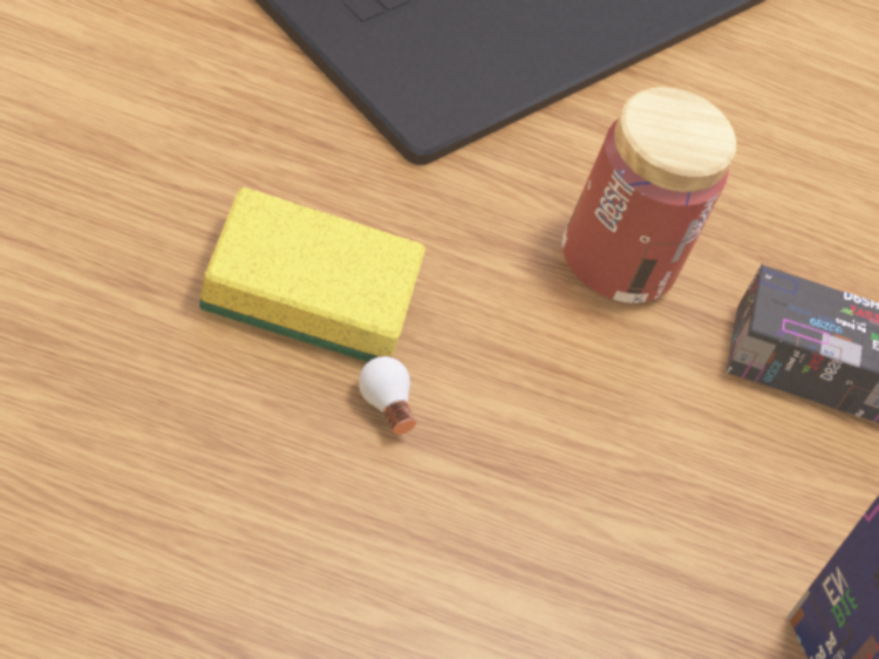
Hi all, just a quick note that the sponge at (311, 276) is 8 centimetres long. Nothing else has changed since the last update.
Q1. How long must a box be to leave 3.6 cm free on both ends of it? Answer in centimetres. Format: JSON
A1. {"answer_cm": 15.2}

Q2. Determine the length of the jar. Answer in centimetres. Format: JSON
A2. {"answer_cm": 9.3}

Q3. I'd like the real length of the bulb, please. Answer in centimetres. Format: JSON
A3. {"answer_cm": 2.8}

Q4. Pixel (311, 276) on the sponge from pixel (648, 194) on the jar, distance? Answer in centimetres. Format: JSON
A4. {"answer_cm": 13.9}

